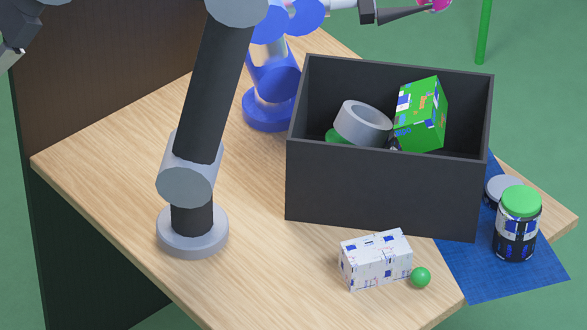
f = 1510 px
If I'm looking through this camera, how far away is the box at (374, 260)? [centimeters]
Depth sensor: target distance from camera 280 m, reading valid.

It looks closer to 284 centimeters, so I'd double-check that 280 m.

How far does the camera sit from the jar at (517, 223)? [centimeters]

Roughly 286 centimeters.

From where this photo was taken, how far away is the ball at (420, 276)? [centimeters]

Roughly 286 centimeters.

